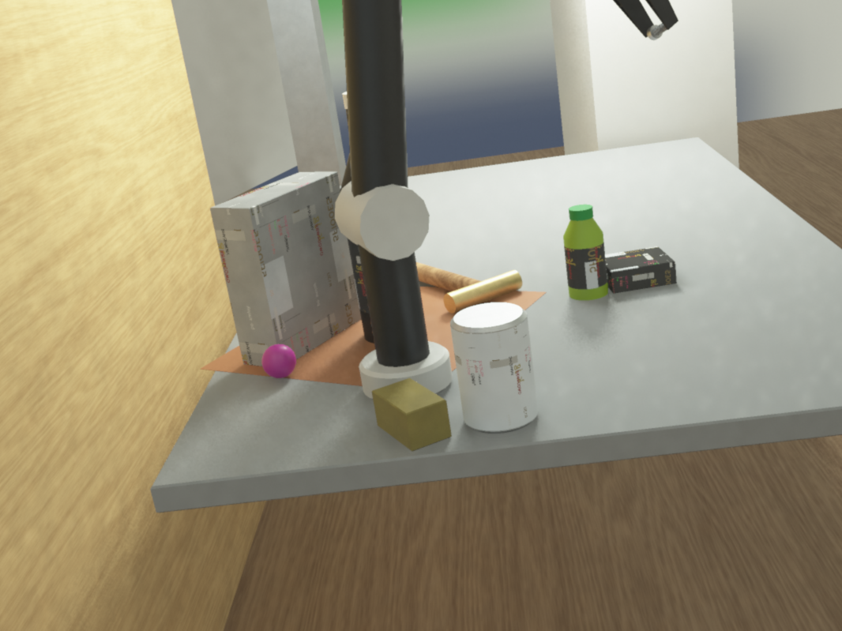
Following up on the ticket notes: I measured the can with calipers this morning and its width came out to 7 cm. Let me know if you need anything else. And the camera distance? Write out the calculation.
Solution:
True span = 7.0 cm (given)
Opposite edges: (457, 372), (533, 363)
Apparent span = √((533 - 457)² + (372 - 363)²) = 77 px
Focal length ≈ 1040 px
Distance from the camera = focal length · true span / apparent span = 1040 · 7.0 / 77 = 94.5 cm
